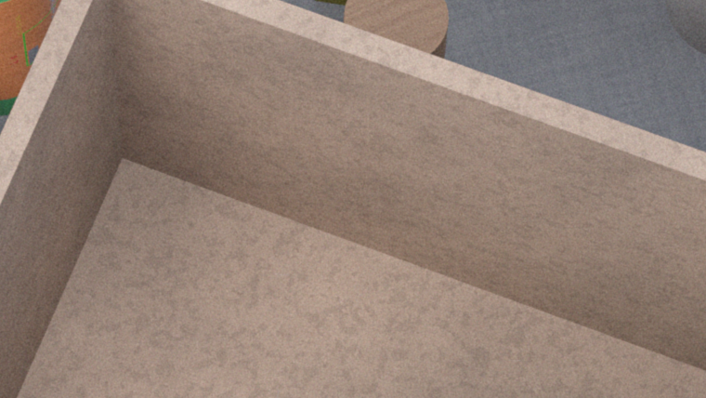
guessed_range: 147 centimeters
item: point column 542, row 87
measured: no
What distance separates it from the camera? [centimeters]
In camera coordinates, point column 542, row 87 has a depth of 154 centimeters.

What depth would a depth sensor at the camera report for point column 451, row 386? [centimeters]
The z-distance from the camera to point column 451, row 386 is 149 centimeters.

